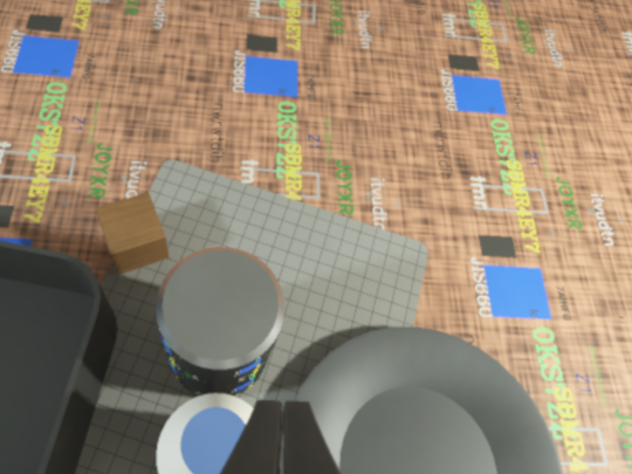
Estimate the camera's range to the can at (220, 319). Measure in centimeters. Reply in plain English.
That's 30.4 centimetres.
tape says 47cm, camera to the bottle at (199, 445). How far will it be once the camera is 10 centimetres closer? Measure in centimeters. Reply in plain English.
That comes to 37 centimetres.
